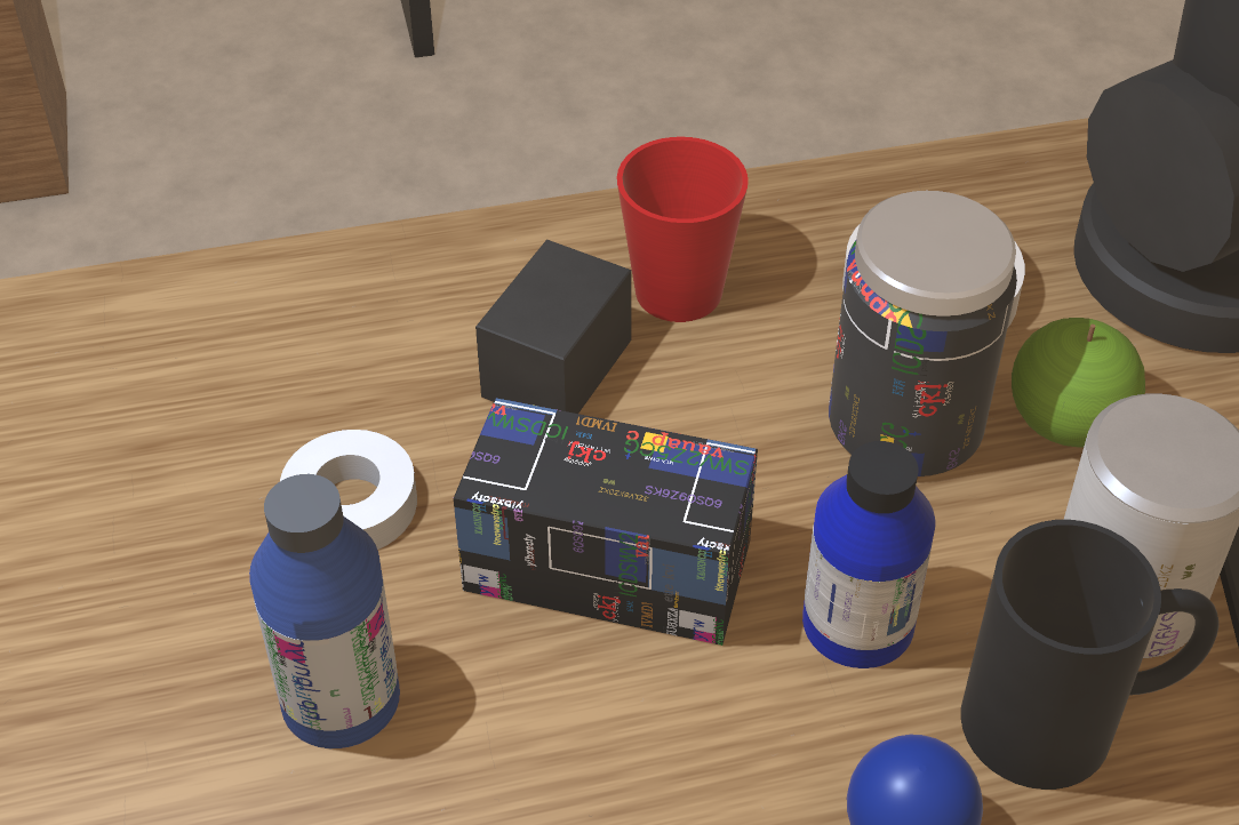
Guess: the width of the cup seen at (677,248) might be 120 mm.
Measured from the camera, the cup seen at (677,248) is 938 mm away.
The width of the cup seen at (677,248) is 61 mm.
